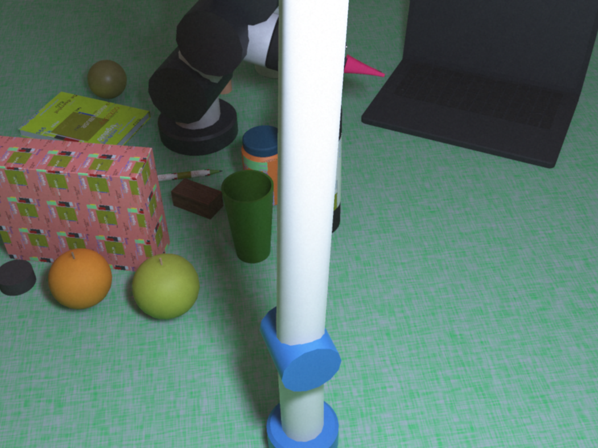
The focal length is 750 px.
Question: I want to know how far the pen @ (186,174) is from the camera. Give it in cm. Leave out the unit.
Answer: 114

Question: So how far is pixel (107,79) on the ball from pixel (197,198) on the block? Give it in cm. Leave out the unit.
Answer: 34

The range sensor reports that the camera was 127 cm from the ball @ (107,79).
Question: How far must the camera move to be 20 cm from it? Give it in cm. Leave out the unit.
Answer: 107

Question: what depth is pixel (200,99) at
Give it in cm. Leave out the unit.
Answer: 111

